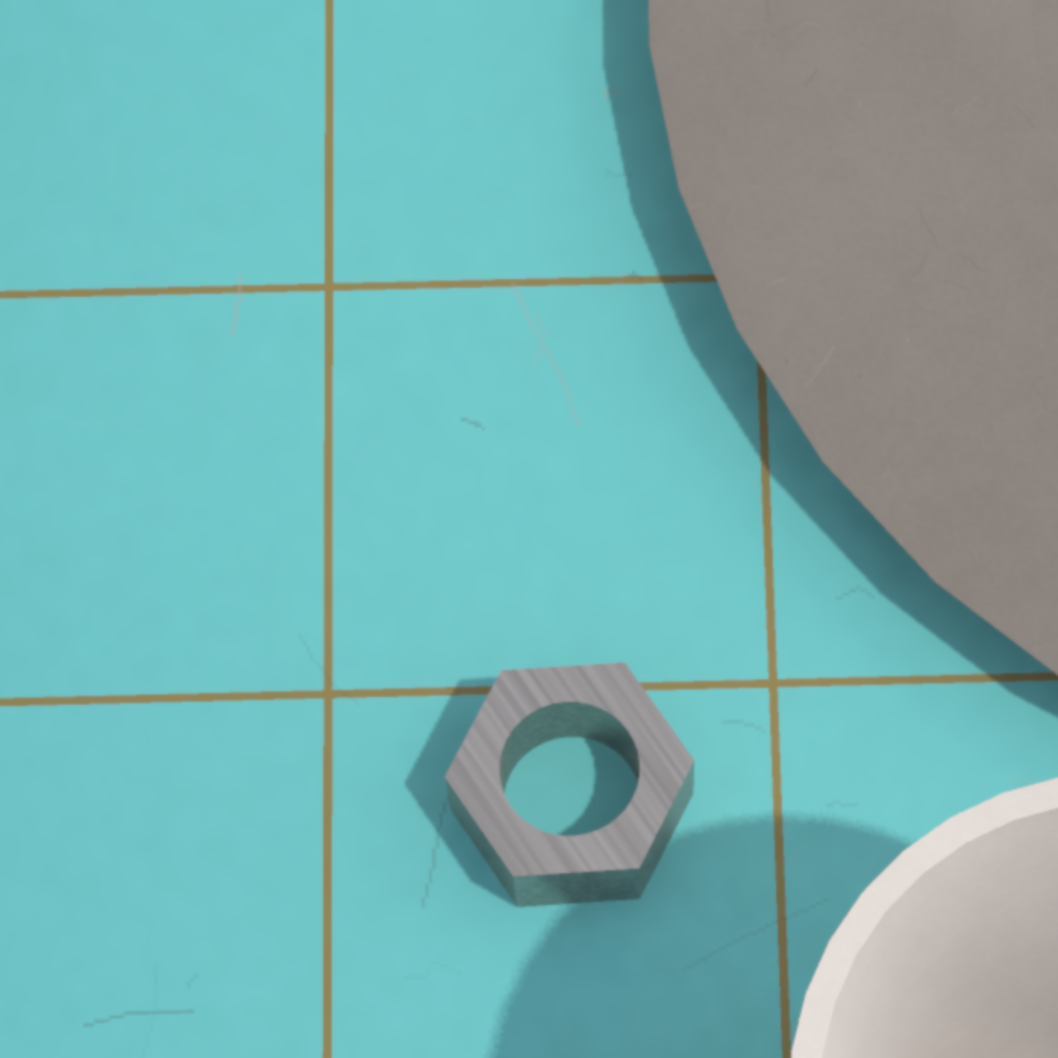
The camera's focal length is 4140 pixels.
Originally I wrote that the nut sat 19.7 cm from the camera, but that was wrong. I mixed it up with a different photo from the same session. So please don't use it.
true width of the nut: 2.9 cm.
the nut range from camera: 49.7 cm.
